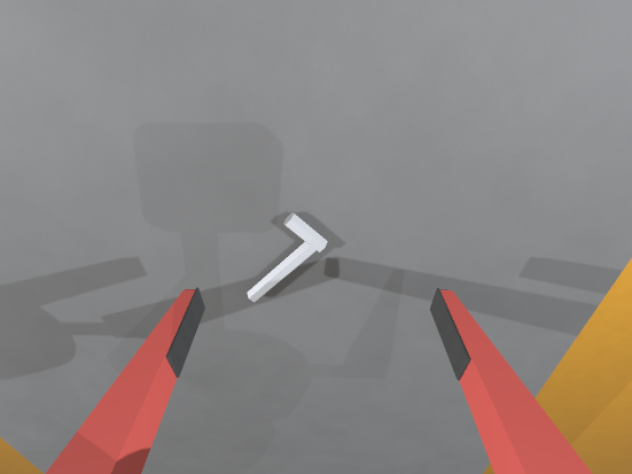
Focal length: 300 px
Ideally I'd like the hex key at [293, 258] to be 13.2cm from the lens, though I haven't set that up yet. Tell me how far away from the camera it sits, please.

17.1cm

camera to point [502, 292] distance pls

19.1cm

